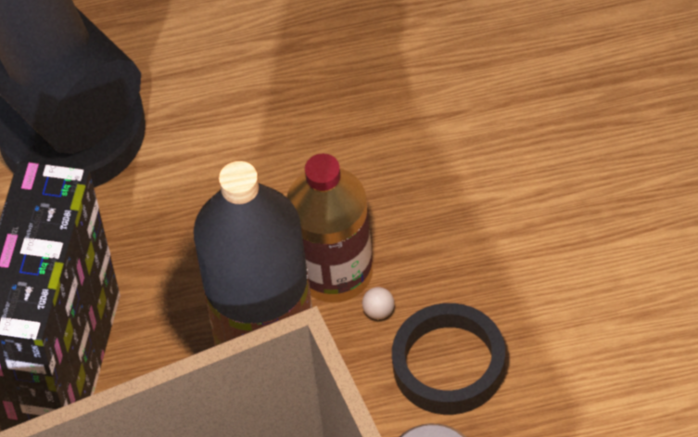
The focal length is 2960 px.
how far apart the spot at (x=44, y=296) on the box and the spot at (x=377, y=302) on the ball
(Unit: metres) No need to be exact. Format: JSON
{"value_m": 0.3}
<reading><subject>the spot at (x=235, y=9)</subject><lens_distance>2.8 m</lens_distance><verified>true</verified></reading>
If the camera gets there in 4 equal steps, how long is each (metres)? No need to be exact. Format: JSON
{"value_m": 0.7}
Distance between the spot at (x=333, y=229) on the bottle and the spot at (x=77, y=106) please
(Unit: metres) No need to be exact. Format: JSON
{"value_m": 0.3}
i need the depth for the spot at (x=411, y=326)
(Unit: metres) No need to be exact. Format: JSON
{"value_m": 2.6}
